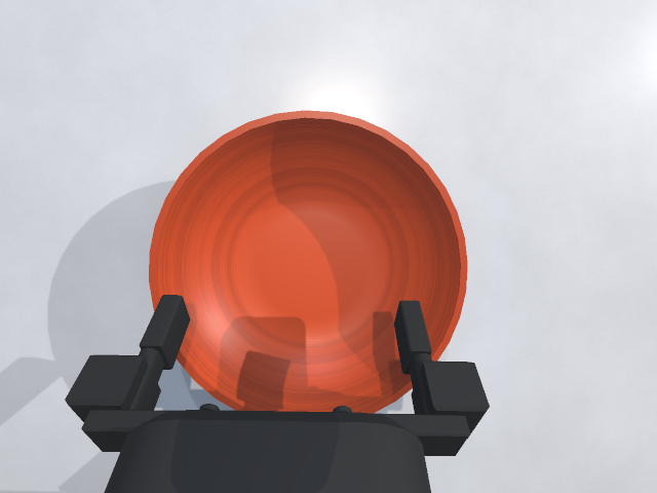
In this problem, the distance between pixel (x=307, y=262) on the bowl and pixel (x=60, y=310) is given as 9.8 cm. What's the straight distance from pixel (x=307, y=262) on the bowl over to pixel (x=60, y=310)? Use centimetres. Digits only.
9.8
